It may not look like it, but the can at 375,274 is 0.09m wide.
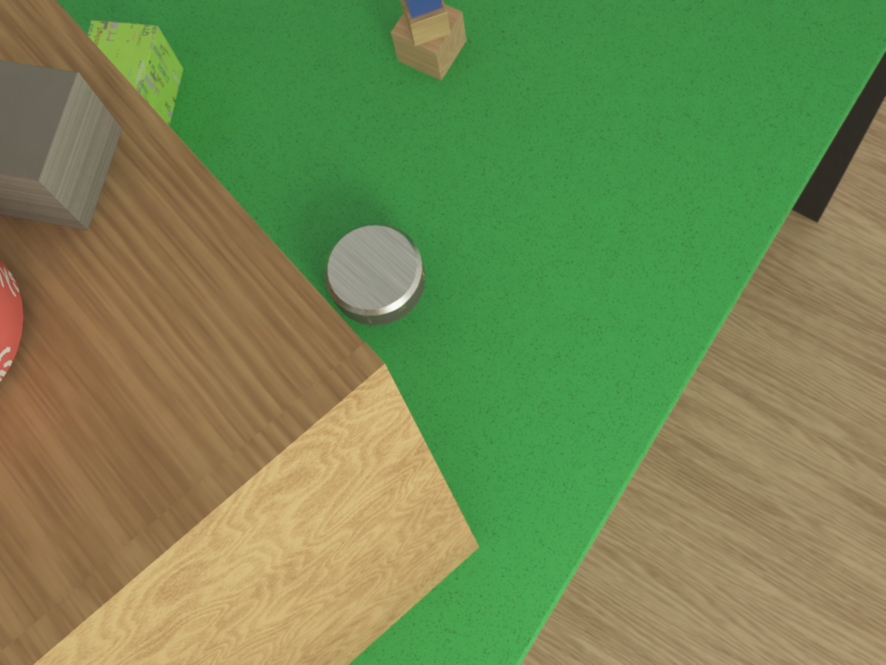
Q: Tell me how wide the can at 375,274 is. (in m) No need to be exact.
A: 0.09
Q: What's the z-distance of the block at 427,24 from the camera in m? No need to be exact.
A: 1.08
